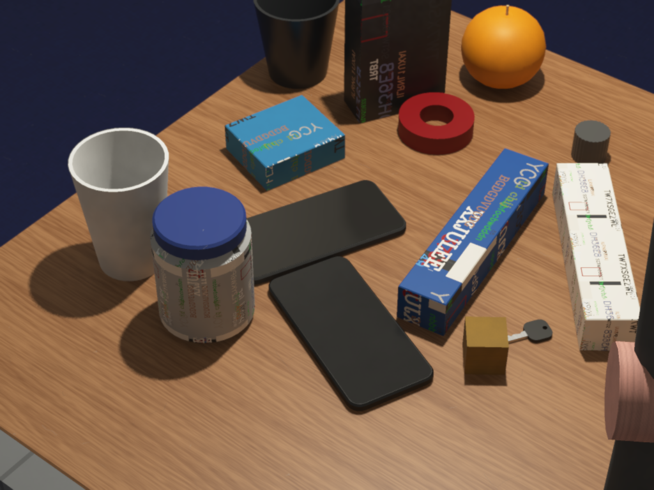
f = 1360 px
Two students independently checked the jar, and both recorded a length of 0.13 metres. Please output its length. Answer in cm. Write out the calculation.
Real span ≈ 13.0 cm (as stated)
So the length is 13.0 cm.
